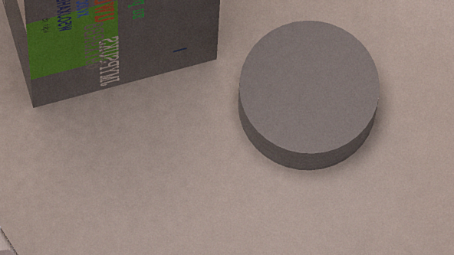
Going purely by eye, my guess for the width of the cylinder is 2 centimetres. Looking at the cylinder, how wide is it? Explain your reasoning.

Depth ≈ 150.5 cm
Endpoints: (238, 91), (378, 99)
Span in pixels = √((378 − 238)² + (99 − 91)²) = 140 px
Focal length ≈ 3880 px
Actual span = depth × span in pixels / focal length = 150.5 × 140 / 3880 = 5.4 cm
